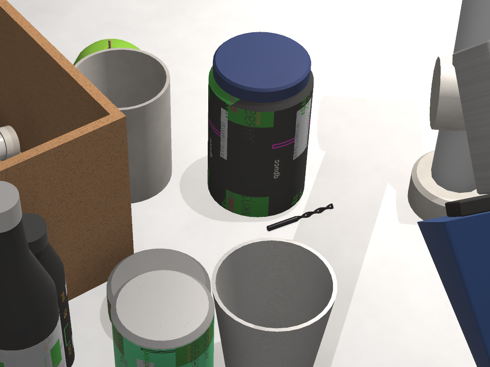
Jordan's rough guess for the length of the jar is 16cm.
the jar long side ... 16.4cm
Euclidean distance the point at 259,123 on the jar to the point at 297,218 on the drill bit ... 11.7cm
